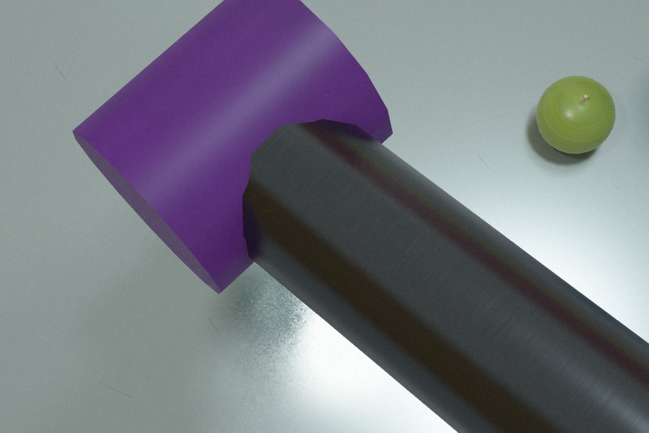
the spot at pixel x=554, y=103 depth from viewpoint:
869 millimetres
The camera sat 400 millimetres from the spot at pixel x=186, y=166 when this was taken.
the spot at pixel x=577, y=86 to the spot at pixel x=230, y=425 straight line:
367 millimetres
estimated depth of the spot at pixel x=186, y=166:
400 millimetres
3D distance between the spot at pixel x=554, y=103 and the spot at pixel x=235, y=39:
501 millimetres
